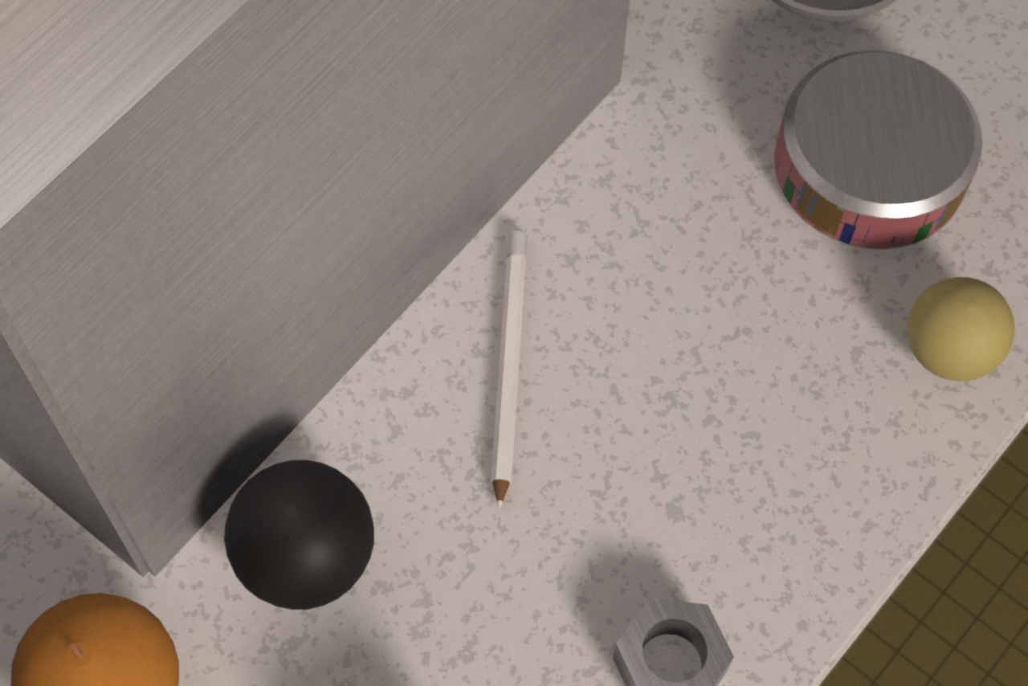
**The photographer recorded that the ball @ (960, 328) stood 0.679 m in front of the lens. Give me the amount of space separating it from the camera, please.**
The range from the camera to the ball @ (960, 328) is 0.679 m.

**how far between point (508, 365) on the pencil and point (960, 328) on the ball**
From point (508, 365) on the pencil to point (960, 328) on the ball it is 0.182 m.

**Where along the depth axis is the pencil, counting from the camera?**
Seen from the camera, the pencil lies at a depth of 0.706 m.

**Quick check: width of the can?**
The can measures 0.083 m across.

